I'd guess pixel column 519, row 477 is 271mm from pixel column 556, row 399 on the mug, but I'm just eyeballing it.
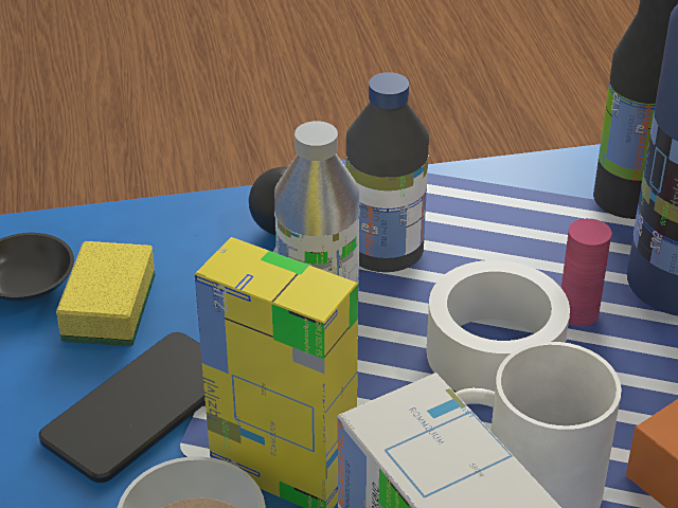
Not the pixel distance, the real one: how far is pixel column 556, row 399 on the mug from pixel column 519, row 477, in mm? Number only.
262

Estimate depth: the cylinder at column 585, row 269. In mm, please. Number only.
1053

